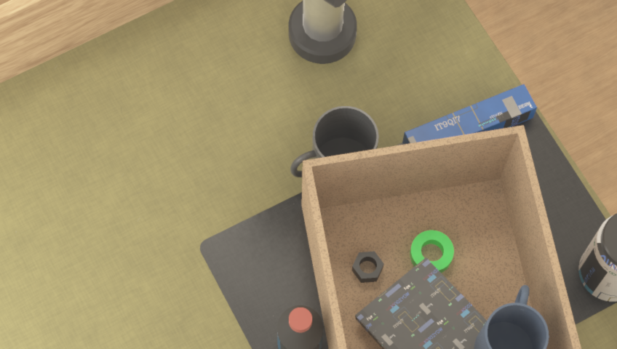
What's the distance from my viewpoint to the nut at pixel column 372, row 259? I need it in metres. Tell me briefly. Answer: Depth: 1.91 m.
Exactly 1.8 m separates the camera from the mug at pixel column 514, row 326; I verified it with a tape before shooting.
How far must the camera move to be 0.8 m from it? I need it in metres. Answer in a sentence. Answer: That comes to 1 m.
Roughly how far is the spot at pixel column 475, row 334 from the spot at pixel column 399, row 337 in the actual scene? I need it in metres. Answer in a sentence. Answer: I get 0.1 m.
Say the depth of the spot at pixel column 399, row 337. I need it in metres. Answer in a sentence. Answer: It's 1.82 m away.
